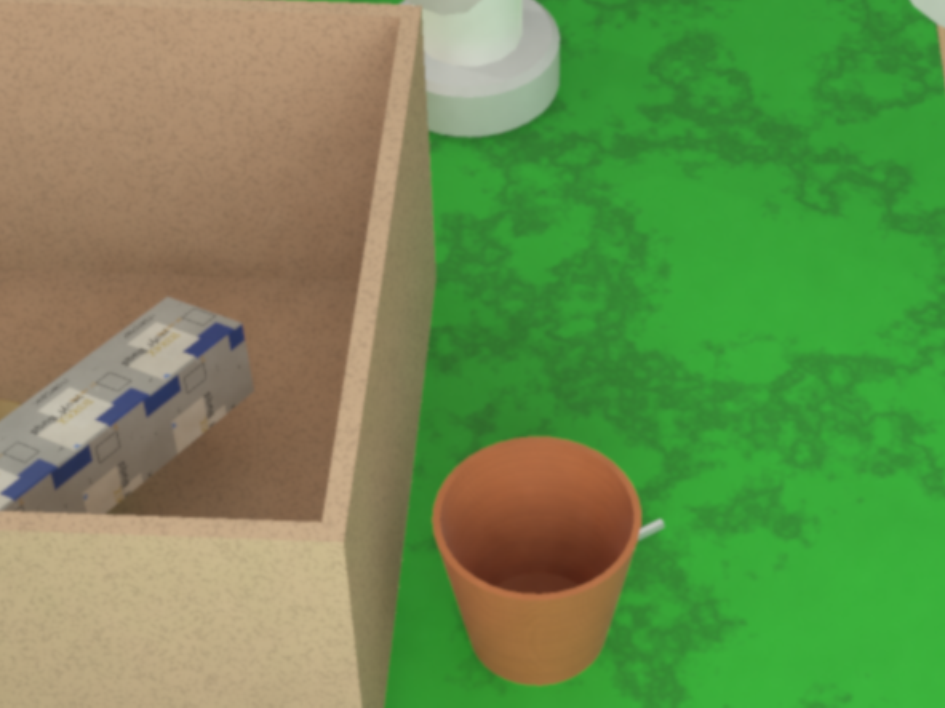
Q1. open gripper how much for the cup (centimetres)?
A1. 8

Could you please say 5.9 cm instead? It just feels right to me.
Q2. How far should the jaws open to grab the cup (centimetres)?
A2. 8

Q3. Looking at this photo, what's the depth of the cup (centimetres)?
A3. 93.7

